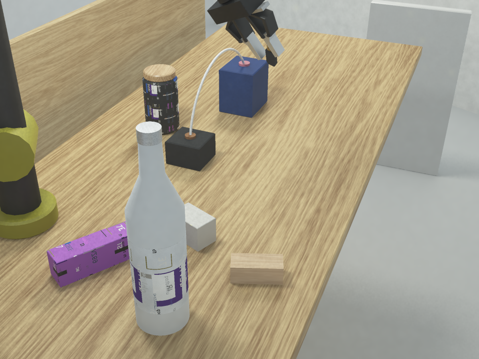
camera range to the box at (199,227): 97.8 cm
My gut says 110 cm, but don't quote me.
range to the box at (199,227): 97.8 cm
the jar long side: 15.1 cm
